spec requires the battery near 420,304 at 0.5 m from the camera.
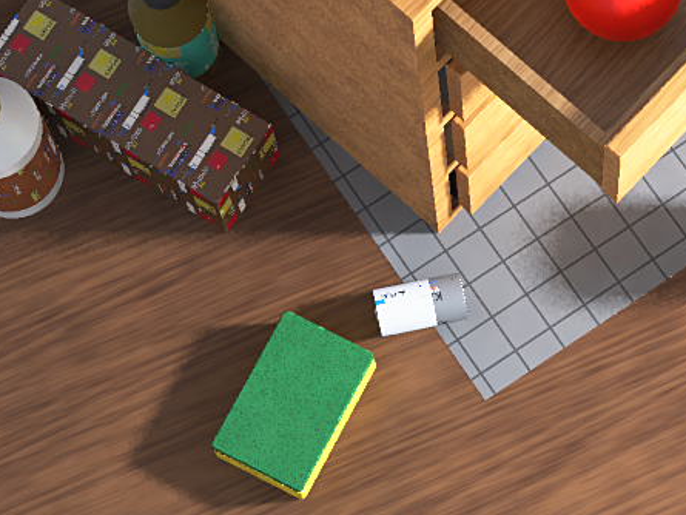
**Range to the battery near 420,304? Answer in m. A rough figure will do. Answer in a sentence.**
I'd say 1.9 m.

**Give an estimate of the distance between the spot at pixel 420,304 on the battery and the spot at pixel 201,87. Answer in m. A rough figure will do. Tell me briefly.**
Estimated: 0.2 m.

